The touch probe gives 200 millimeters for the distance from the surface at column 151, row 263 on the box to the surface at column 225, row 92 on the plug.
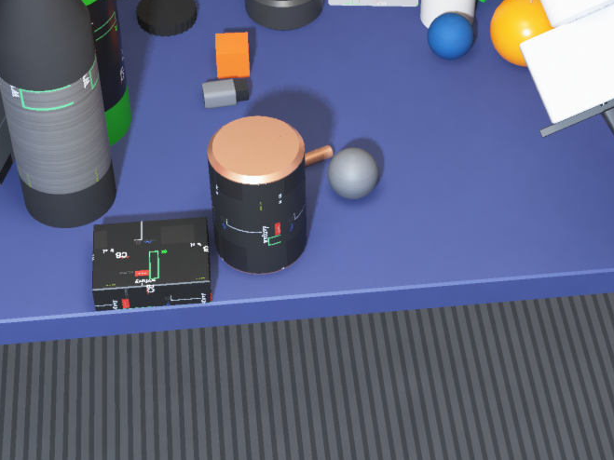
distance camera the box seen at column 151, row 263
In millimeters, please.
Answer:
1092 millimeters
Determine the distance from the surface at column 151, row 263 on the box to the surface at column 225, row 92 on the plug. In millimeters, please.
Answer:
200 millimeters
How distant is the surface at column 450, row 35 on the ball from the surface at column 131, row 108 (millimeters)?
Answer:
273 millimeters
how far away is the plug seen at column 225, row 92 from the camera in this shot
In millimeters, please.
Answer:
1230 millimeters
